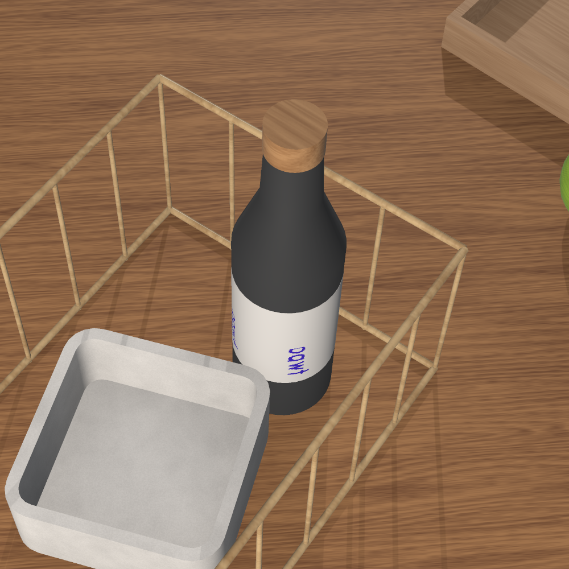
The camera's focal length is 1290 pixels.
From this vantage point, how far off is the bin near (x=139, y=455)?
746 millimeters

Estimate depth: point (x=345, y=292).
815 millimeters

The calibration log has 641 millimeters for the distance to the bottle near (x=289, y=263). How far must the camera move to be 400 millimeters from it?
241 millimeters

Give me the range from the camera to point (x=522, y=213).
854 millimeters

